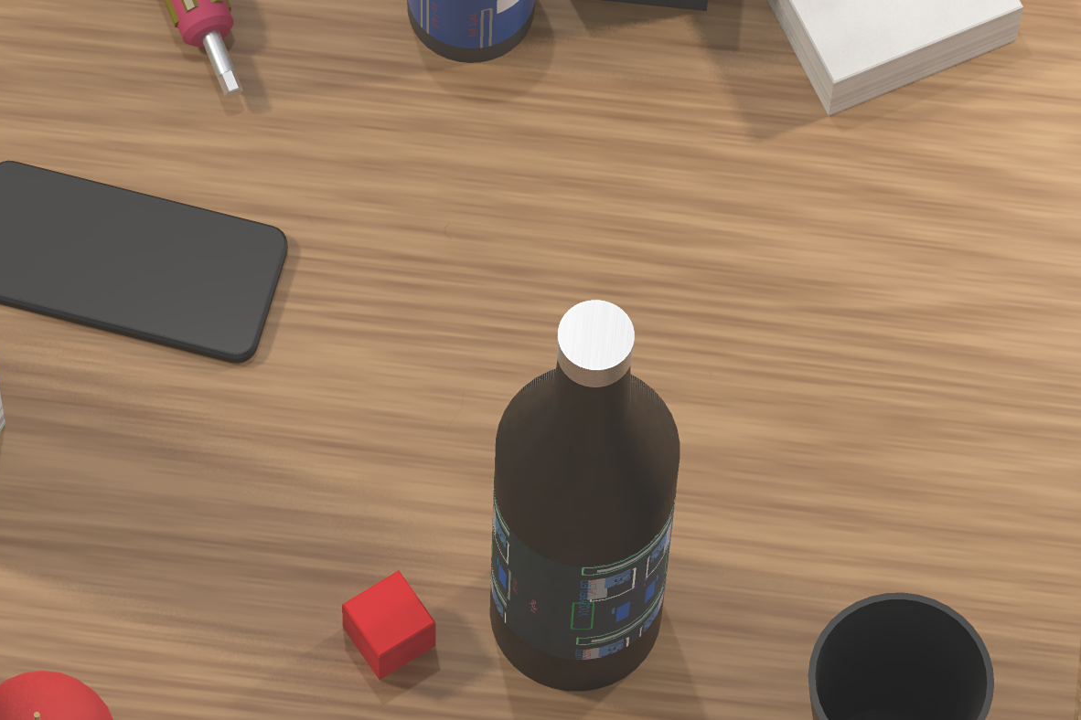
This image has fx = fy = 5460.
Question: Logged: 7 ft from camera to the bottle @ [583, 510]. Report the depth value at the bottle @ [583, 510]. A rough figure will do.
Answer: 7 ft.

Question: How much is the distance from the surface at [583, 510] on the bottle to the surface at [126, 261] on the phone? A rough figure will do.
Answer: 1 ft.

